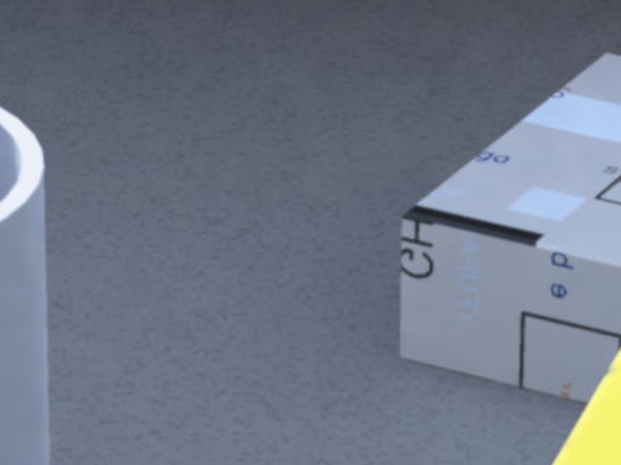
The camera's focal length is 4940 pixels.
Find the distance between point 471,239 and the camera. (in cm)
84.7 cm
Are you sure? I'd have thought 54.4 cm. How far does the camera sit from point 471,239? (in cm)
84.7 cm
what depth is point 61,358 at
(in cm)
86.4 cm
